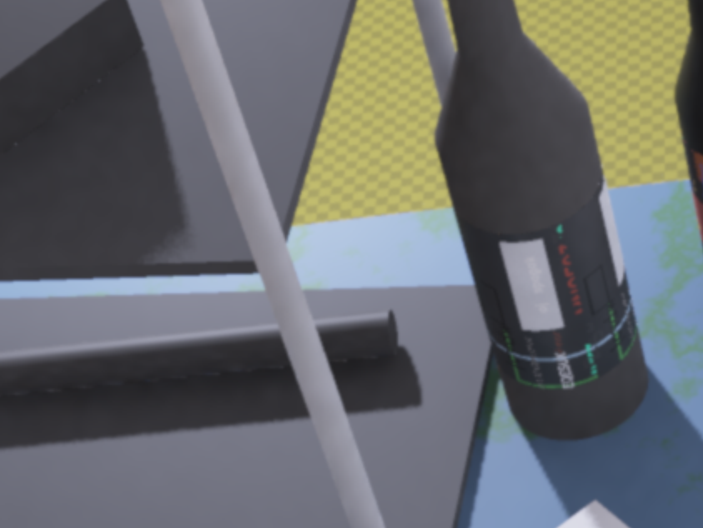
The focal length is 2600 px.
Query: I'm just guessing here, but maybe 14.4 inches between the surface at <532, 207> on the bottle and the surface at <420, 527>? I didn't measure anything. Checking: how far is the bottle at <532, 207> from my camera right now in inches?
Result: 48.5
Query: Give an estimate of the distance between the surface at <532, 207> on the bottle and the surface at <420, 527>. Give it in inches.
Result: 7.4
